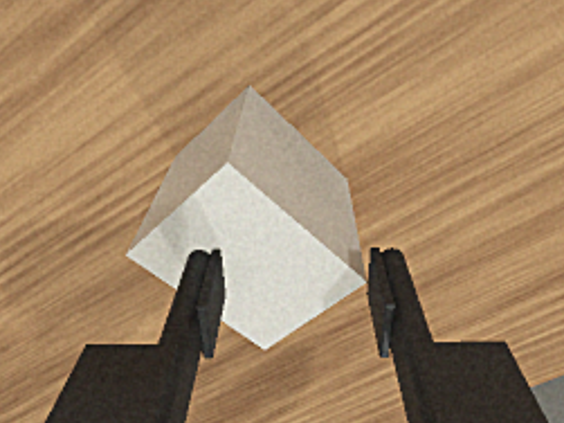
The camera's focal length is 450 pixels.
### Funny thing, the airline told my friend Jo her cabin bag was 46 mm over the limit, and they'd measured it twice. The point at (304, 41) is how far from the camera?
around 128 mm

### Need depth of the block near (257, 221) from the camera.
around 103 mm

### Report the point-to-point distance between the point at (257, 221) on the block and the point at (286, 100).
around 52 mm

